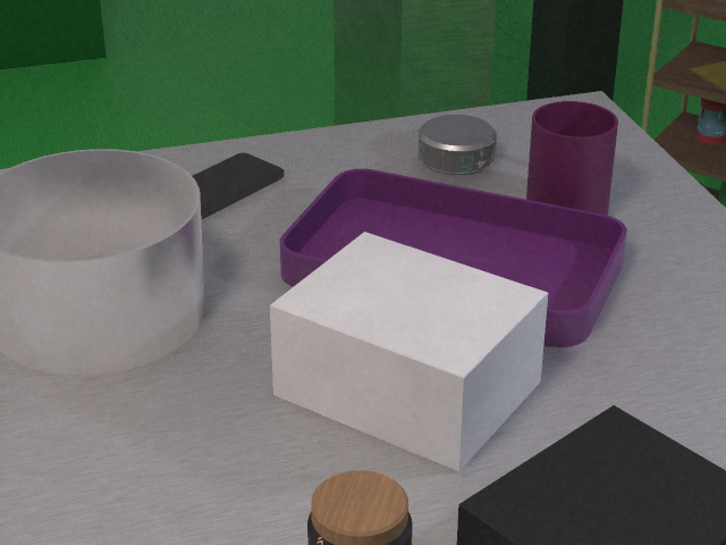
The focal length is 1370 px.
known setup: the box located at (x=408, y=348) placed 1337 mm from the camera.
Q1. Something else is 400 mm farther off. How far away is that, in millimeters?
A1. That comes to 1737 mm.

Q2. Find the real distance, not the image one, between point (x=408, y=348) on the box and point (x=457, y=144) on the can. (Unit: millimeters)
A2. Going straight from point (x=408, y=348) on the box to point (x=457, y=144) on the can covers 591 mm.

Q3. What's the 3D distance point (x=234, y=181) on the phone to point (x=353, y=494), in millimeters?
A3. From point (x=234, y=181) on the phone to point (x=353, y=494) it is 786 mm.

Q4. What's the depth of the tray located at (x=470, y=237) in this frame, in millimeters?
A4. The camera is separated from the tray located at (x=470, y=237) by 1737 mm.

